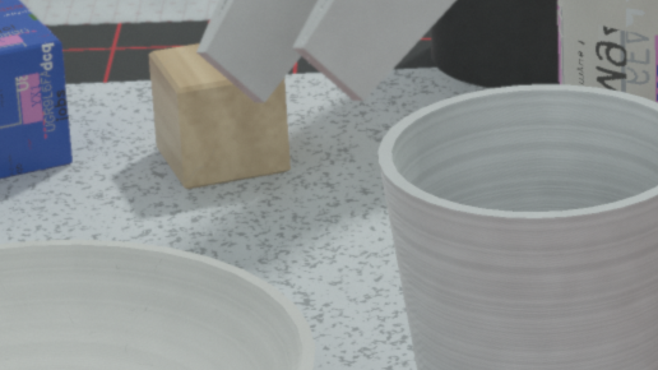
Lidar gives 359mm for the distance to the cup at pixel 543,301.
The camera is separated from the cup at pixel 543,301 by 359mm.
